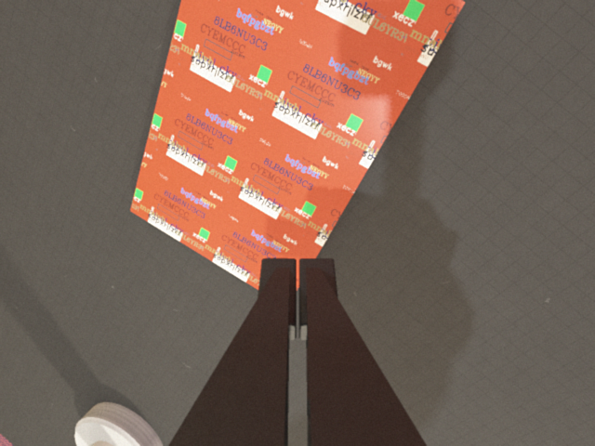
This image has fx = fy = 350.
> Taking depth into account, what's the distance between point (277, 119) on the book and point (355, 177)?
49 mm
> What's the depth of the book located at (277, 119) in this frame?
177 mm
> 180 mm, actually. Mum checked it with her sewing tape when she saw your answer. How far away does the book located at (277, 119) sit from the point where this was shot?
180 mm
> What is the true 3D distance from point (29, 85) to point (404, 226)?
260 mm
